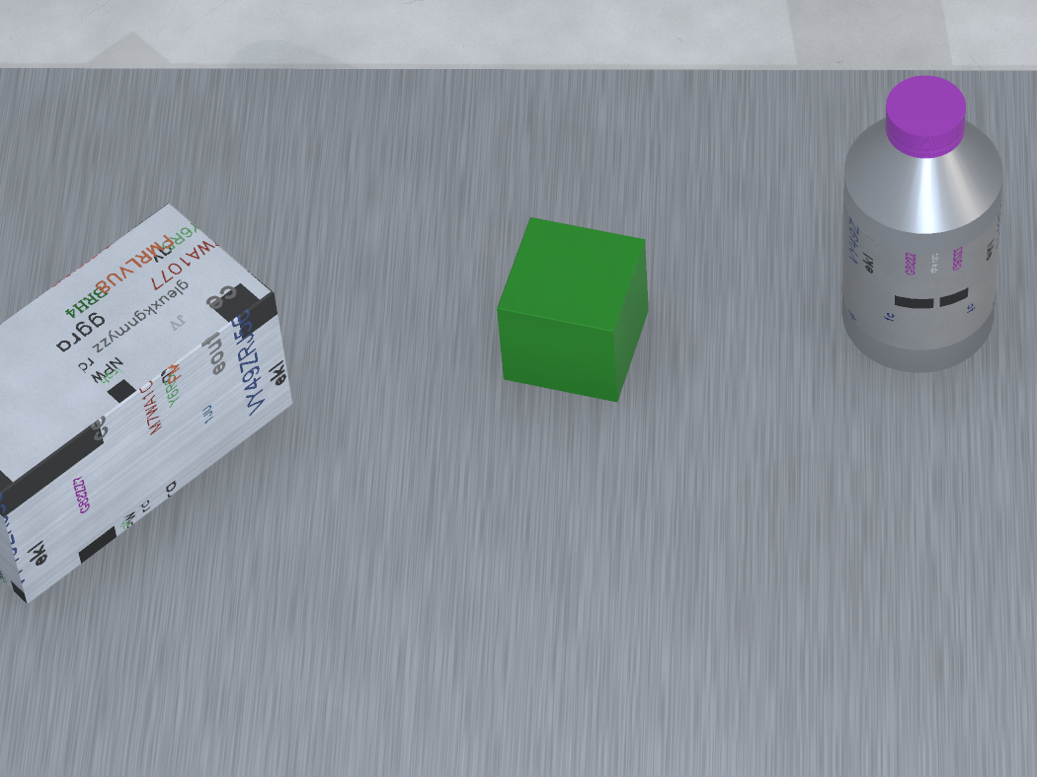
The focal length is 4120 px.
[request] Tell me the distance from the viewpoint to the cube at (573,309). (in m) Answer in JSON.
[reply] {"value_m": 1.6}
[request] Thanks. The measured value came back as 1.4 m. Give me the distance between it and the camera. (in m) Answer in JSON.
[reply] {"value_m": 1.4}
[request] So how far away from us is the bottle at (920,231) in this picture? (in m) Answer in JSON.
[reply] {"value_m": 1.37}
